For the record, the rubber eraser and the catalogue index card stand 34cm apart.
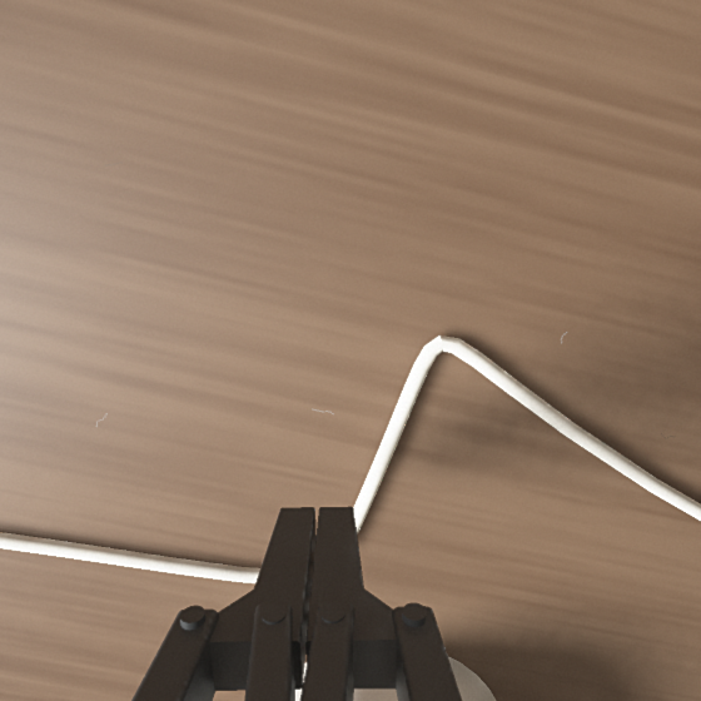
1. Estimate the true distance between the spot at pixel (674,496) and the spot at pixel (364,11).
about 16.4cm
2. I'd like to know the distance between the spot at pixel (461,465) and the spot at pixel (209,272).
about 9.5cm
